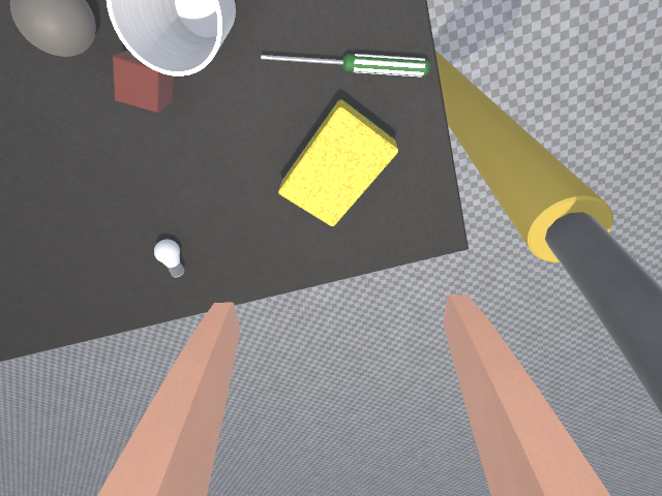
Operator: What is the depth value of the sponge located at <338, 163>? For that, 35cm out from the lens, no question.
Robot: 35cm
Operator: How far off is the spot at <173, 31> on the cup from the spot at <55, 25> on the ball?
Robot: 7.9cm
